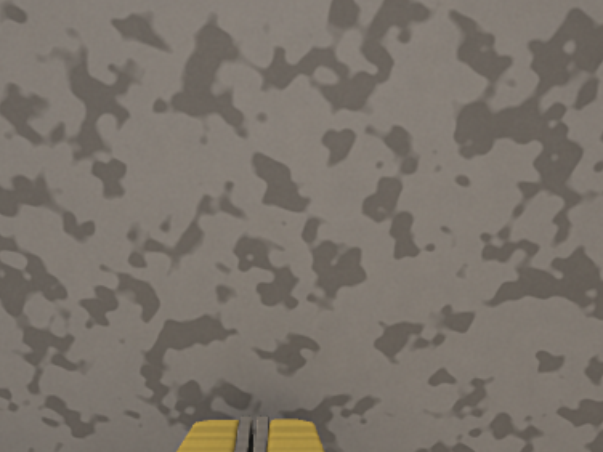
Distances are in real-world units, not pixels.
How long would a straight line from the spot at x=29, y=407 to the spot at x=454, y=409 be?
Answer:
7.5 cm
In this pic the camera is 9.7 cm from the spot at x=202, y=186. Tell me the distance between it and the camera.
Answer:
9.7 cm
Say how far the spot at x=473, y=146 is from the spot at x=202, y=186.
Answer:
4 cm
